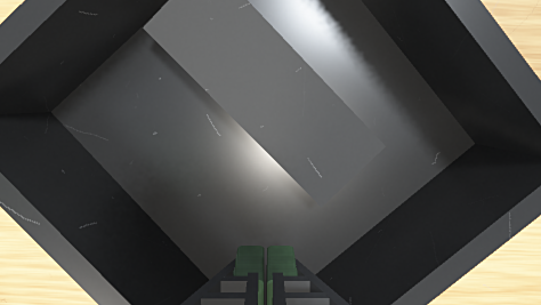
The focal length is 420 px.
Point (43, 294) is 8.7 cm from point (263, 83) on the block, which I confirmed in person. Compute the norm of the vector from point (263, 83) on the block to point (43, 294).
8.7 cm
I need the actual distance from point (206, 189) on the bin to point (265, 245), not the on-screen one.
about 2.2 cm
